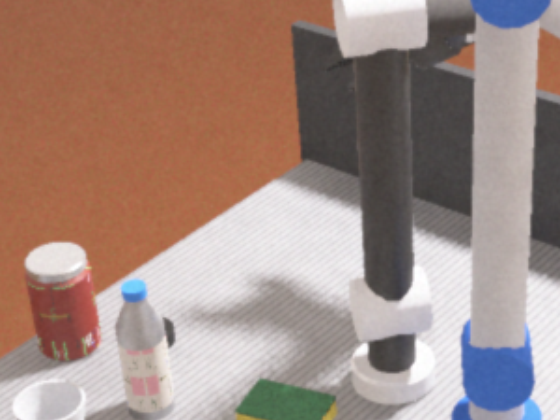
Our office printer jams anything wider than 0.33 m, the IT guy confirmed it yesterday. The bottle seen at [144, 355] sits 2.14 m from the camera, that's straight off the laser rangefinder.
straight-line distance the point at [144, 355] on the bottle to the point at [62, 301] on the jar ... 0.2 m
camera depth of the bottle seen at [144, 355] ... 2.14 m
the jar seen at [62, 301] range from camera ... 2.28 m
